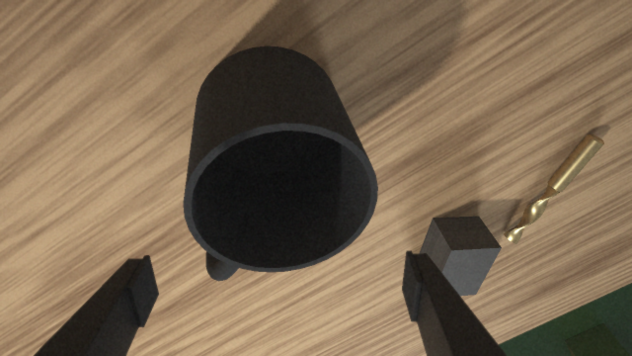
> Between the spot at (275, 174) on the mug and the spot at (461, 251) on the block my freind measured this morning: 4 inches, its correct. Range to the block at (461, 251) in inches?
8
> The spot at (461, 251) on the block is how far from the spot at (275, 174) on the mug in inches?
4
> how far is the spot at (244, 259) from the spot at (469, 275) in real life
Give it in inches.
5
